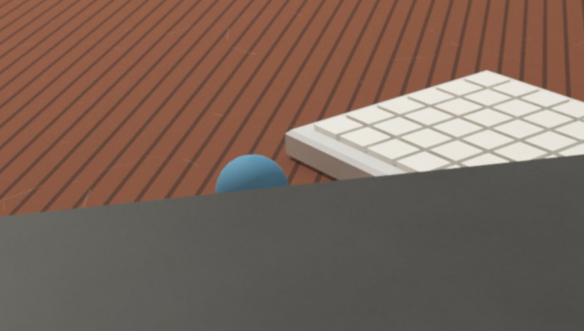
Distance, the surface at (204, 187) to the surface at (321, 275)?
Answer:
That's roughly 0.26 m.
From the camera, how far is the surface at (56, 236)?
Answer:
0.28 m from the camera.
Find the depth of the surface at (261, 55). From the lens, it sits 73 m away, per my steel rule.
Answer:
Roughly 0.684 m. The 73 m figure must have the wrong number or unit.
